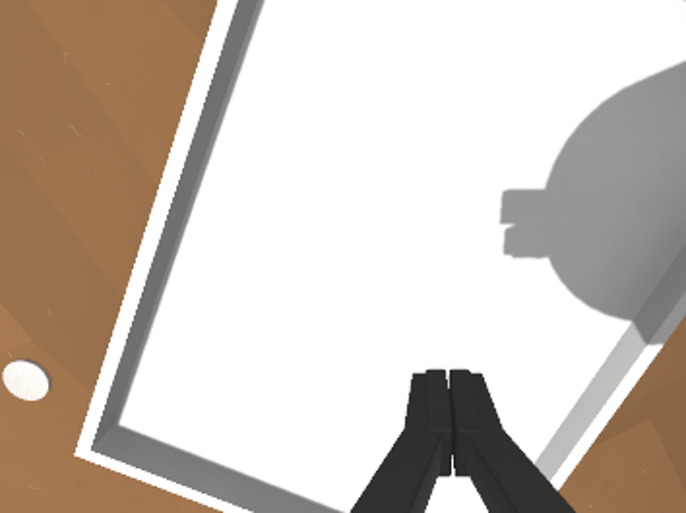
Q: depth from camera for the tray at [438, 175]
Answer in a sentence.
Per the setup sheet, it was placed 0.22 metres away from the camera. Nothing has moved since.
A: I'll go with the given 0.22 metres.
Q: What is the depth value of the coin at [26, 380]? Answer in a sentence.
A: That's 0.285 metres.
